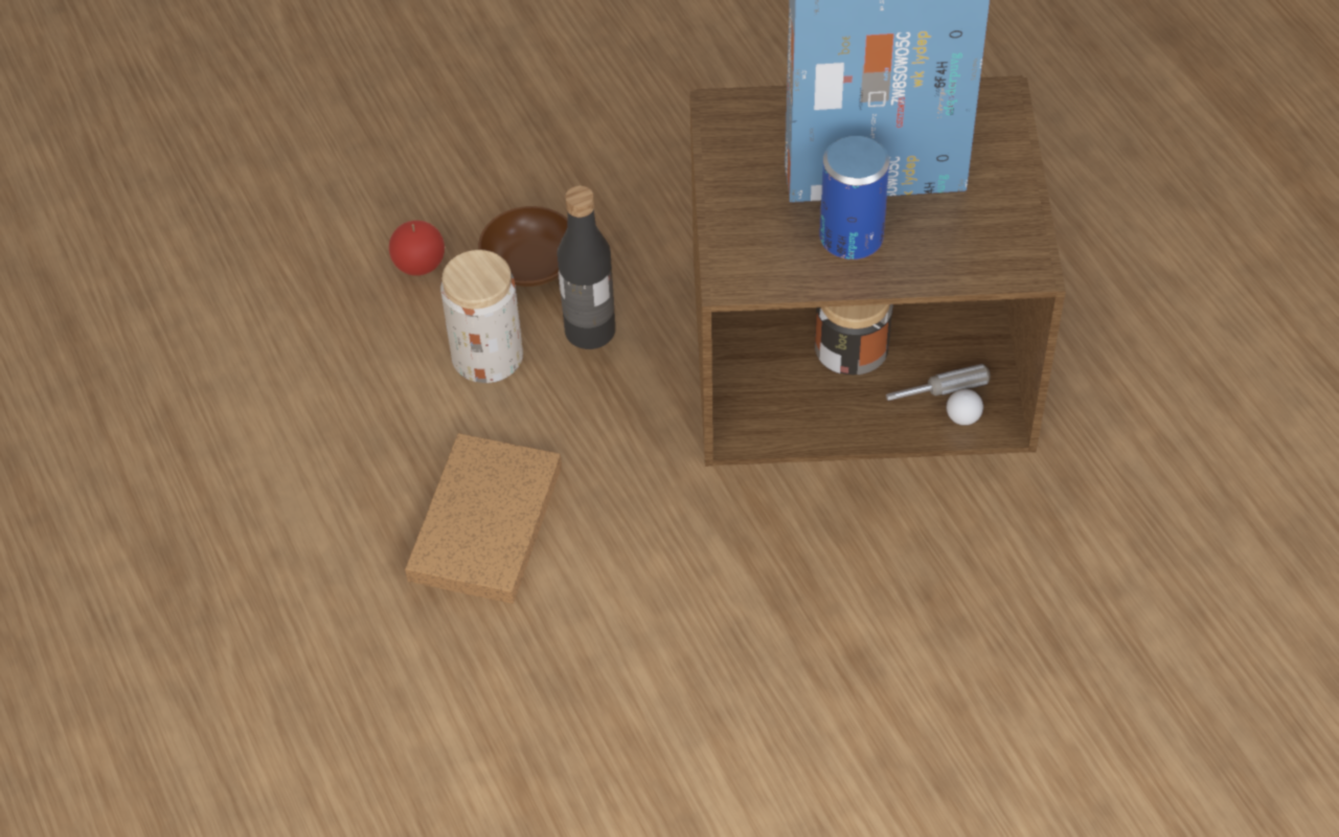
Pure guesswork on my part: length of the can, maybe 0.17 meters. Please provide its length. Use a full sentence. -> Along its longest axis, the can measures 0.13 meters.
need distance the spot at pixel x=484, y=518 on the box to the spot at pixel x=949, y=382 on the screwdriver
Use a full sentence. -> As the crow flies, the spot at pixel x=484, y=518 on the box to the spot at pixel x=949, y=382 on the screwdriver is 0.54 meters.
